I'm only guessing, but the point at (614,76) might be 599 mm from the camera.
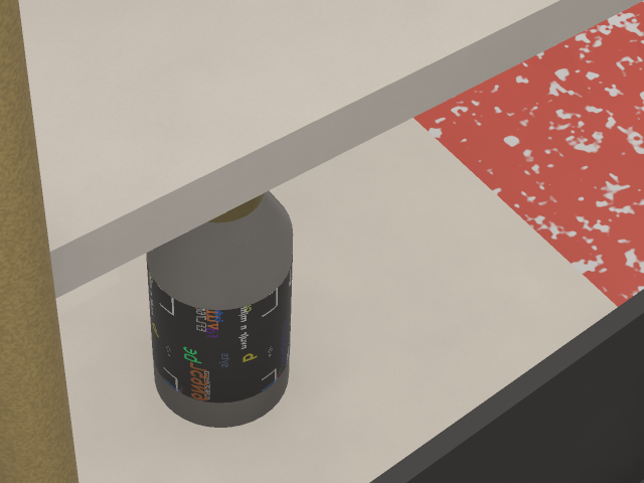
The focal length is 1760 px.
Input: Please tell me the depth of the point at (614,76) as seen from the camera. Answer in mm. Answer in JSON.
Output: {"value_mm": 787}
